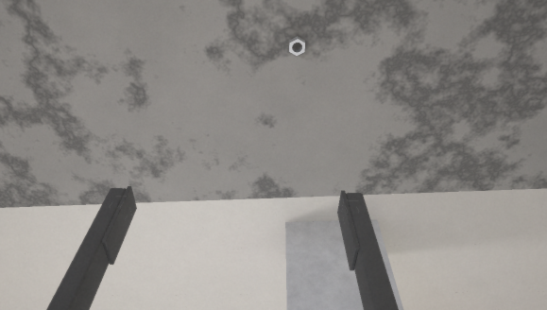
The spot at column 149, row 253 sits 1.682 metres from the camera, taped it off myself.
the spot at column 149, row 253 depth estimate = 1.682 metres
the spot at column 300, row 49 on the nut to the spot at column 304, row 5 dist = 0.03 metres
